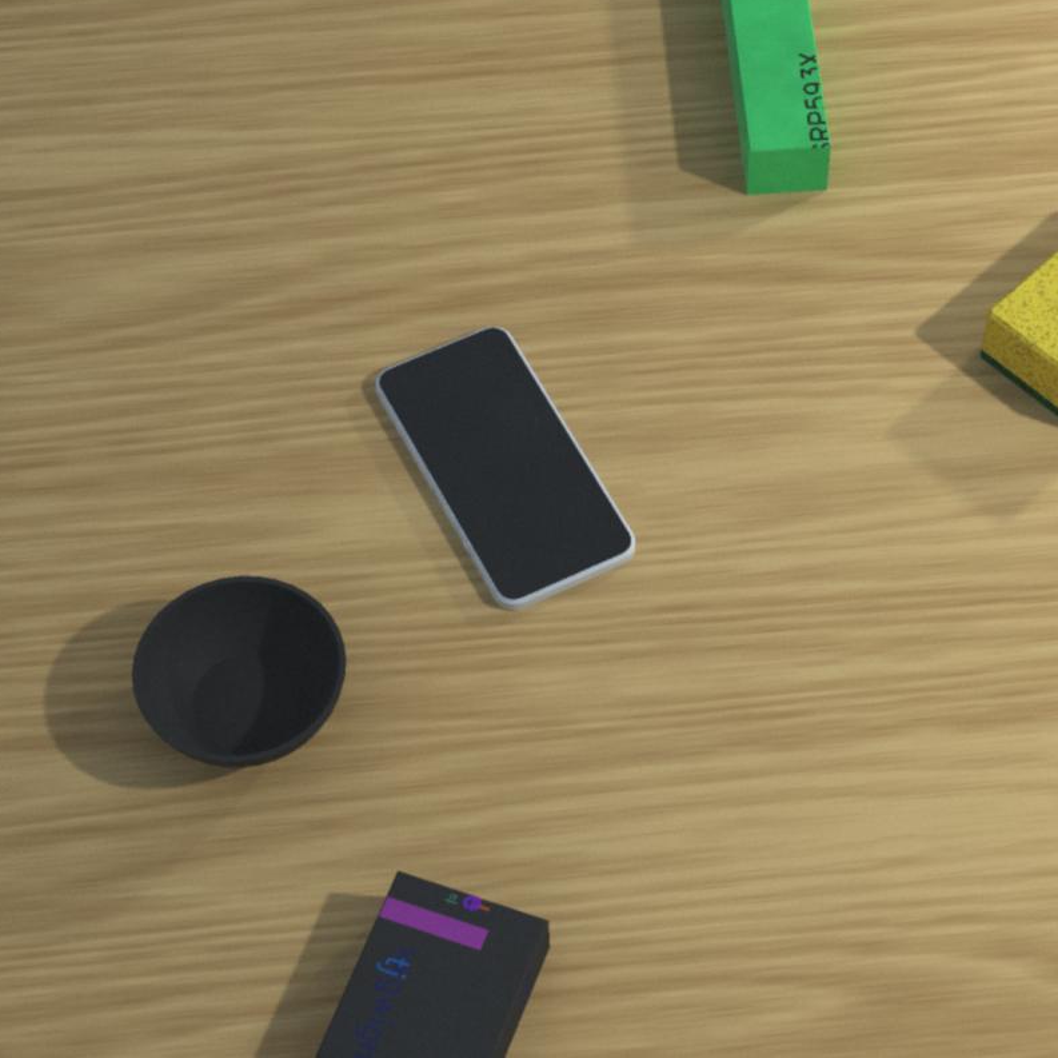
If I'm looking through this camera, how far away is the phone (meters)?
about 1.44 metres
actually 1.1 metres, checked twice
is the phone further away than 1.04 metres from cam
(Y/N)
Y
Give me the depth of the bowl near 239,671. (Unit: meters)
about 1.06 metres
